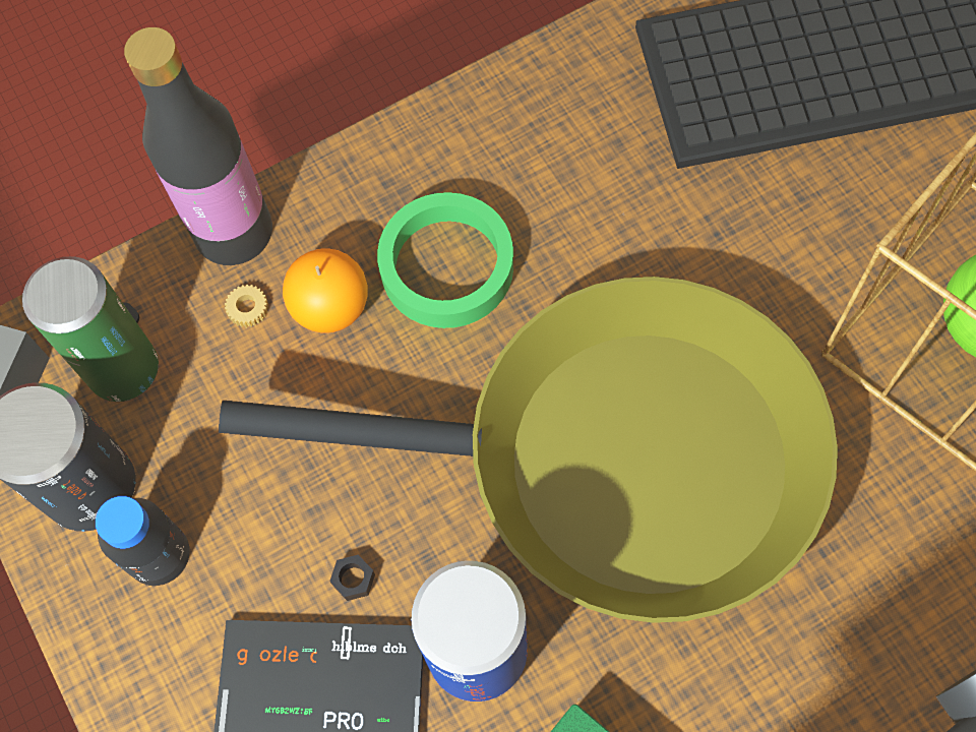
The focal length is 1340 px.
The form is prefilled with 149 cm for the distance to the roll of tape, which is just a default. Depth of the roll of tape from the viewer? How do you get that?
Physical size ~ 9.6 cm
Opposite edges: (379, 267), (512, 253)
Size in pixels = sqrt((512 - 379)**2 + (267 - 253)**2) = 134 px
Depth = focal length * physical size / size in pixels = 1340 * 9.6 / 134 = 96.0 cm
